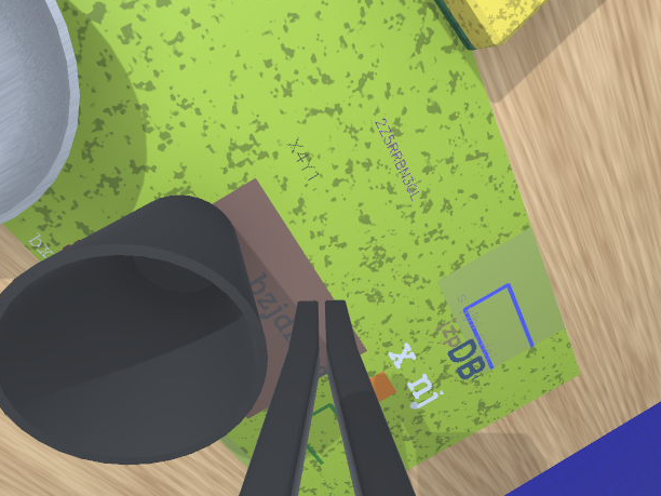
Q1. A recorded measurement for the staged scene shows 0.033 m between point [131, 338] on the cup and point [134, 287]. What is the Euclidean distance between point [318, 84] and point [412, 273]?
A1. Straight line: 0.129 m.

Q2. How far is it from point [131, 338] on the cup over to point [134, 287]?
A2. Using the given value, 0.033 m.

